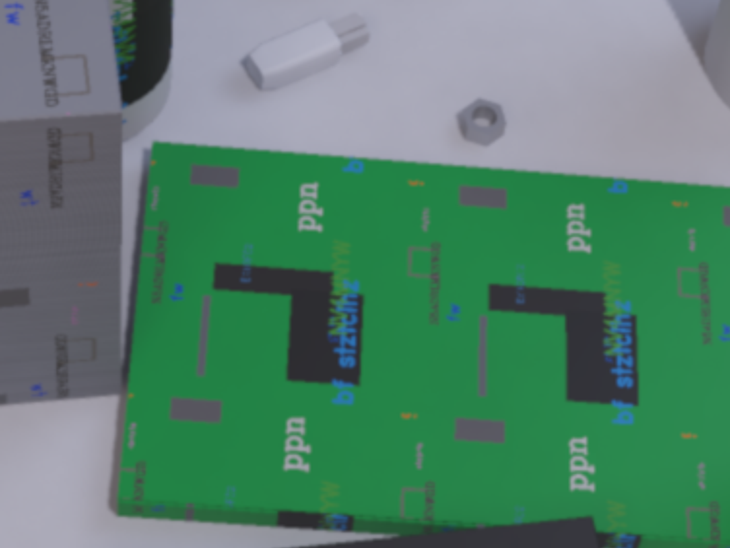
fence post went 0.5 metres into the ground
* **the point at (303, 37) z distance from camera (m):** 1.015
